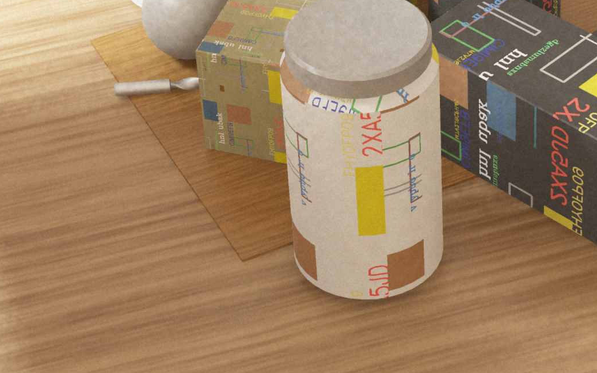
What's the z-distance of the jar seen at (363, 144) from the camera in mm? It's about 1174 mm away.
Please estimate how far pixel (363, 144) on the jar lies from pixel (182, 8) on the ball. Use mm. Roughly 246 mm in a straight line.
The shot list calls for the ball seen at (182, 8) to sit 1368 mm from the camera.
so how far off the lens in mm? Estimated at 1382 mm.
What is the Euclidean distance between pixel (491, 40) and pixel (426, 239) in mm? It's about 131 mm.
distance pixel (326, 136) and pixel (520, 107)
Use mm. Straight line: 137 mm.
